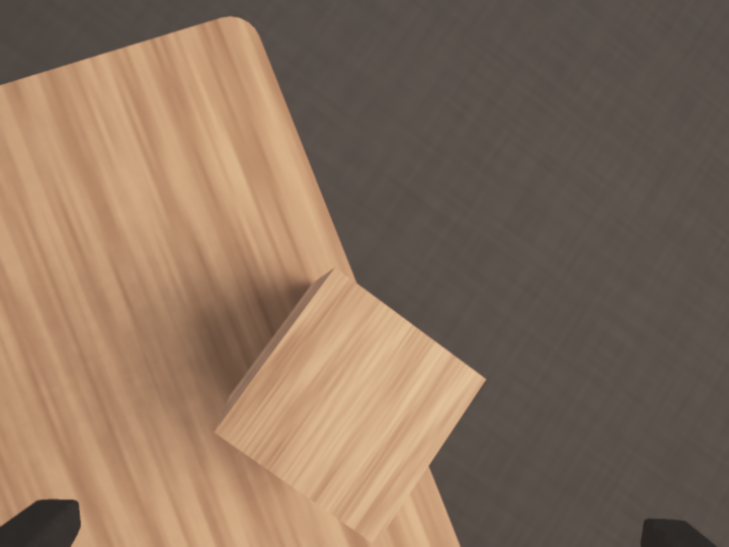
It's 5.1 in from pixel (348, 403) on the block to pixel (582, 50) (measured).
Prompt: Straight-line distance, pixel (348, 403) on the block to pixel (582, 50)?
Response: 5.1 in

